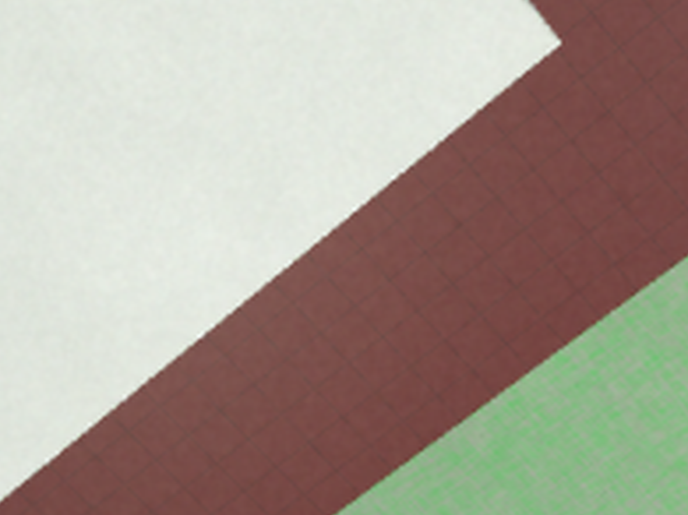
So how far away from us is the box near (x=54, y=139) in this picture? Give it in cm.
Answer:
36.8 centimetres
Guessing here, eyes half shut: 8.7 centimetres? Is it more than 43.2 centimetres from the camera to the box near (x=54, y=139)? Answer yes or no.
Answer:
no
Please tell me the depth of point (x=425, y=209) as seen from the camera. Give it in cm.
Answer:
47.4 centimetres
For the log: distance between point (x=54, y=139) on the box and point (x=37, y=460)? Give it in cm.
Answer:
8.4 centimetres
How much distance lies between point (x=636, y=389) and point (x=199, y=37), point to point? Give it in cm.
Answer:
89.4 centimetres
